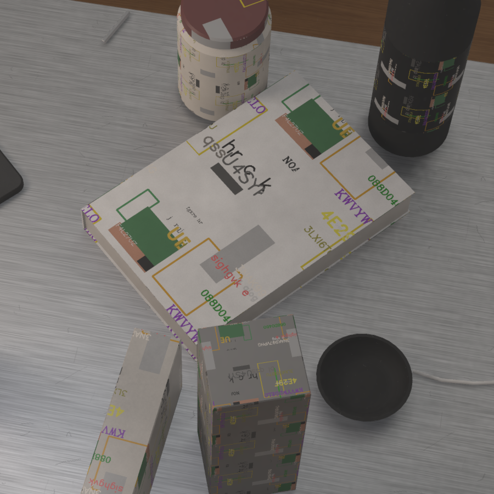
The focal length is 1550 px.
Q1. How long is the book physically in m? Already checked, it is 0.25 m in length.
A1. 0.25 m

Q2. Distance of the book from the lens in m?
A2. approximately 1.38 m

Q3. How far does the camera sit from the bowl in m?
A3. approximately 1.33 m

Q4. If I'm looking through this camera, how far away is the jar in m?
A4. approximately 1.37 m

